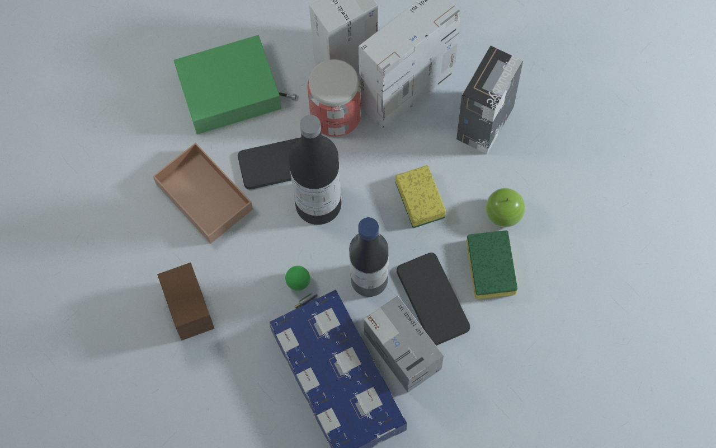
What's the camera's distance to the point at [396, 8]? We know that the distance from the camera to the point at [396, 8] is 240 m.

That 240 m doesn't fit this picture. I'd estimate 244 cm.

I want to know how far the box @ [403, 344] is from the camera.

around 214 cm

